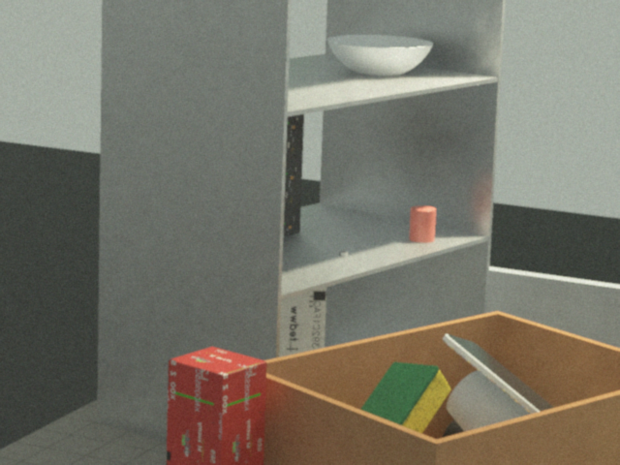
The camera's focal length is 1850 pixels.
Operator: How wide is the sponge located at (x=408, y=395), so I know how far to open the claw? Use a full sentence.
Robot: For the sponge located at (x=408, y=395), the width is 0.07 meters.
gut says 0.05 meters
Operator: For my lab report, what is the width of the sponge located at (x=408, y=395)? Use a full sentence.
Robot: Width-wise, the sponge located at (x=408, y=395) comes in at 0.07 meters.
